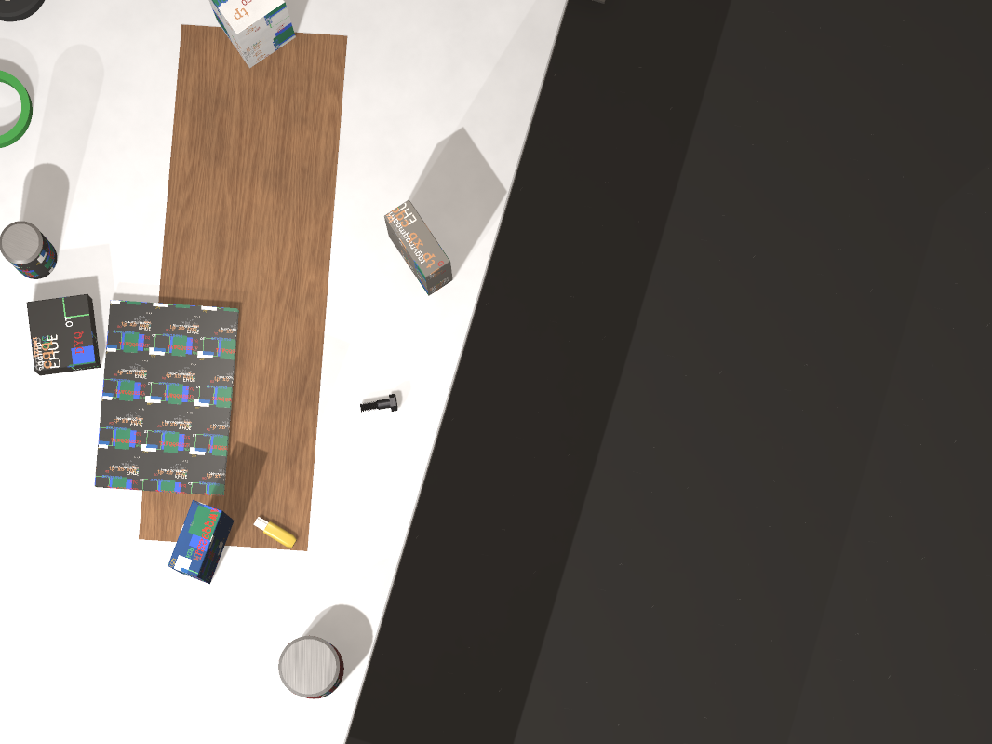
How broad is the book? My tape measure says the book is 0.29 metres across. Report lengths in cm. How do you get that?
Real size ≈ 29.0 cm (your figure)
Answer: 29.0 cm
